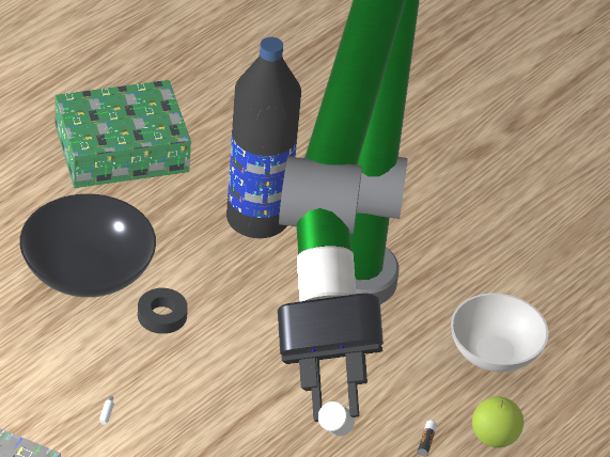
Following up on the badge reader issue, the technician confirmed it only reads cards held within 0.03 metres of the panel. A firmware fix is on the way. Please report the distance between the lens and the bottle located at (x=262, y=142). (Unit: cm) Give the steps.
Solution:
Actual size ≈ 8.5 cm
Edges: (232, 135), (296, 140)
Size in the image = √((296 - 232)² + (140 - 135)²) = 64 px
Focal length ≈ 2350 px
Depth = focal length · actual size / size in the image = 2350 · 8.5 / 64 = 312.1 cm
